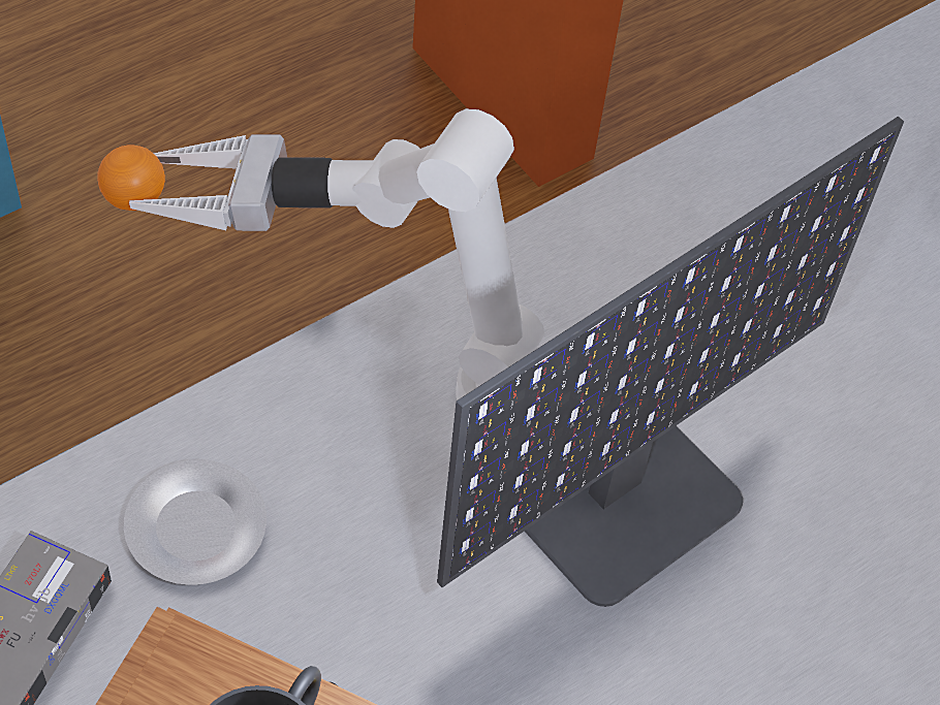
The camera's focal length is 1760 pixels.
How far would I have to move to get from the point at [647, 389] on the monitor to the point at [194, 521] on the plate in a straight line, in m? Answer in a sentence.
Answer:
Measured point to point, the point at [647, 389] on the monitor and the point at [194, 521] on the plate are 0.51 metres apart.
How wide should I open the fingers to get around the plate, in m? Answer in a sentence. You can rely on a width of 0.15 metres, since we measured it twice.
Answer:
Edge to edge, the plate spans 0.15 metres.
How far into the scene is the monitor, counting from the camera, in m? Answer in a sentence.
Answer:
In camera coordinates, the monitor has a depth of 1.7 metres.
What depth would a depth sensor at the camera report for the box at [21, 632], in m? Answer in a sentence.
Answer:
The box at [21, 632] sits 1.76 metres from the camera.
